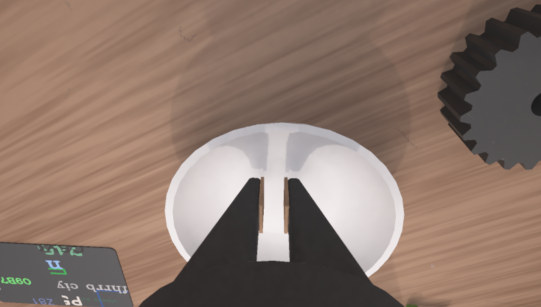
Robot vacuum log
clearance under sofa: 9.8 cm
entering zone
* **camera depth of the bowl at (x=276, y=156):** 14.5 cm
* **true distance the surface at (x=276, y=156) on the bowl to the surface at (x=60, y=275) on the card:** 15.3 cm
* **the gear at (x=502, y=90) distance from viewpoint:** 10.8 cm
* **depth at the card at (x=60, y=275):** 20 cm
